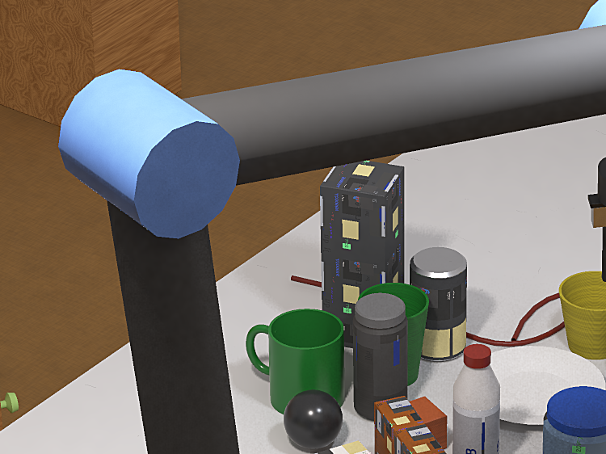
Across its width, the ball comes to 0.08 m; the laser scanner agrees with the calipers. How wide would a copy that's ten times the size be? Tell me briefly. That comes to 0.8 m.
